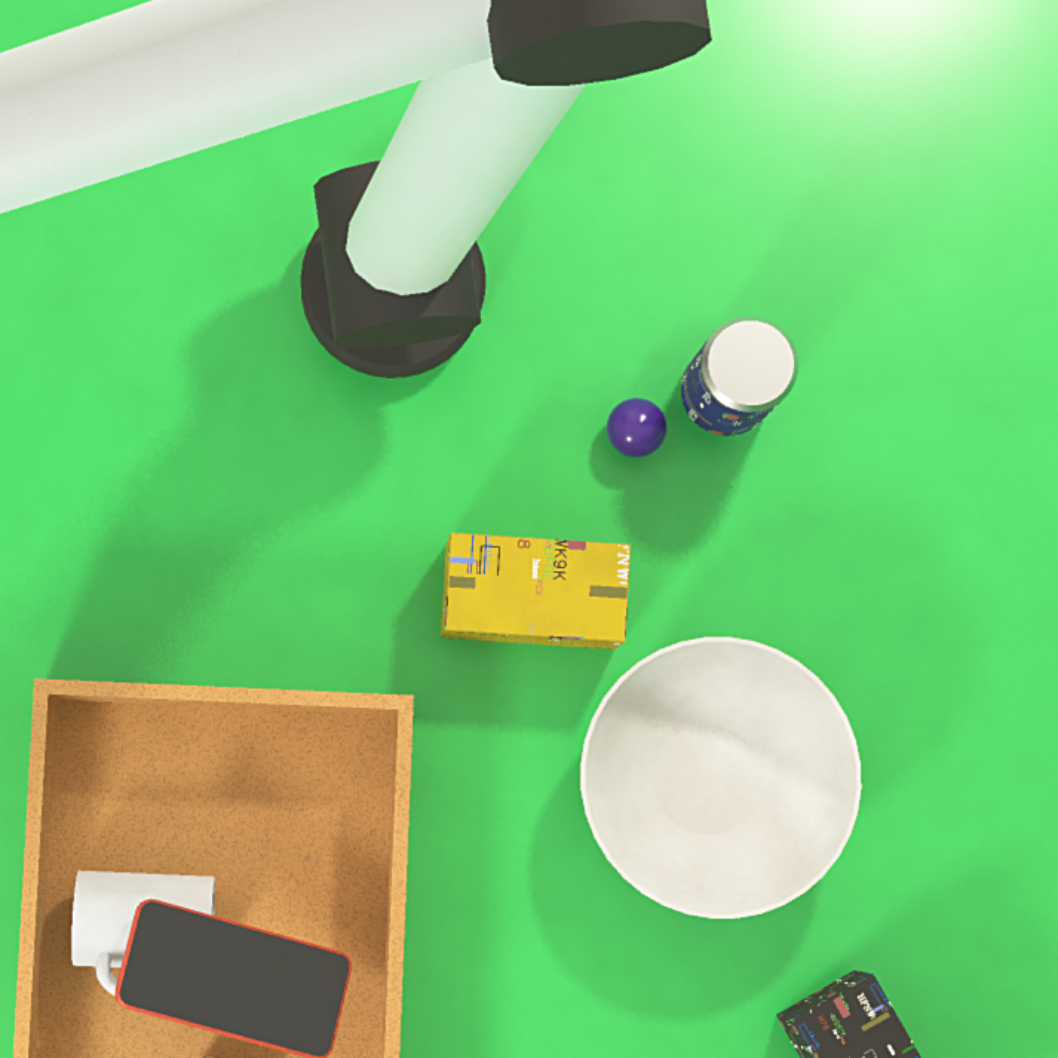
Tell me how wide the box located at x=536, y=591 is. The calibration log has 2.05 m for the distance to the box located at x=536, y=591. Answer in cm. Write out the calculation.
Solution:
Distance ≈ 205.0 cm (given)
Edge pixels: (532, 643), (539, 538)
Size in the image = sqrt((539 - 532)^2 + (643 - 538)^2) = 105 px
Focal length ≈ 2970 px
Actual size = distance * size in the image / focal length = 205.0 * 105 / 2970 = 7.2 cm
